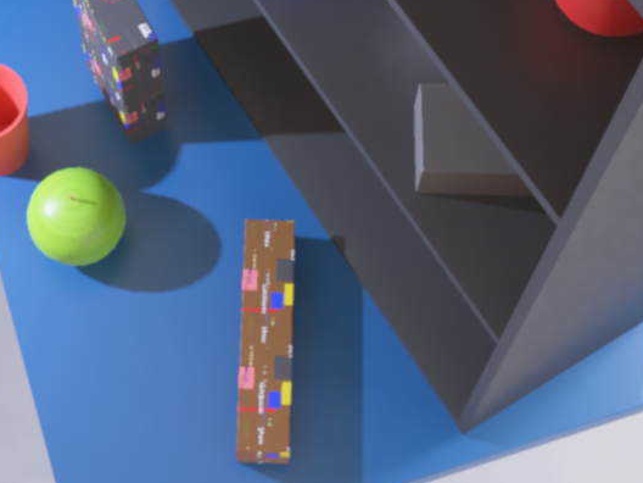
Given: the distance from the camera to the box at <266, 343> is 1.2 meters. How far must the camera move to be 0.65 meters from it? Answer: 0.55 meters
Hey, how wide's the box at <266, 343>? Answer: 0.04 meters
